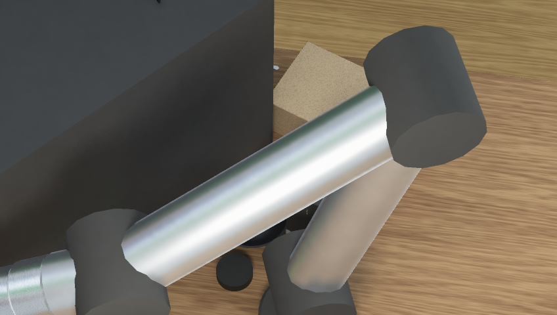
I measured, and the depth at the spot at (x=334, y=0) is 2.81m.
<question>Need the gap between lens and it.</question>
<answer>2.81m, going by the figure you gave.</answer>
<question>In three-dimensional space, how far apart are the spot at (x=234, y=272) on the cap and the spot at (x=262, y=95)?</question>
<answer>0.25m</answer>
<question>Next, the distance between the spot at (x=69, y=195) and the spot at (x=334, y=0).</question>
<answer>Straight line: 1.45m.</answer>
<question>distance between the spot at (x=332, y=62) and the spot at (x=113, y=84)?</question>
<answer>0.46m</answer>
